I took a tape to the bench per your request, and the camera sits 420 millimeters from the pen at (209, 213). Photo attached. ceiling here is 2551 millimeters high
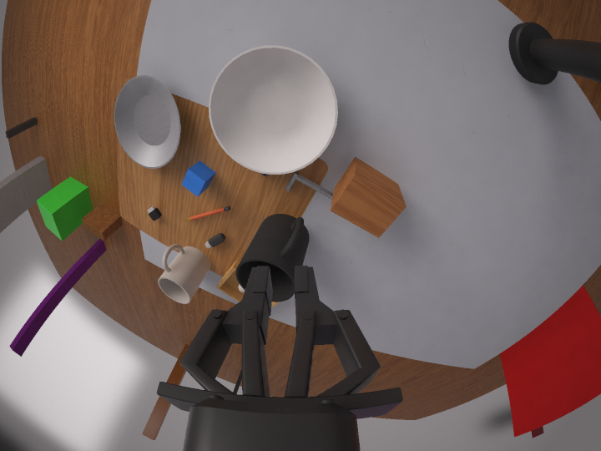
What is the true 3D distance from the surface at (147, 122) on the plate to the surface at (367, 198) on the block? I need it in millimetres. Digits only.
381

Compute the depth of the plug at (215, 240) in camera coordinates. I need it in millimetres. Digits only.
449

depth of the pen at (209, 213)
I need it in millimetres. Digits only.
420

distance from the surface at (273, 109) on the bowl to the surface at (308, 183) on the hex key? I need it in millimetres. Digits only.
116

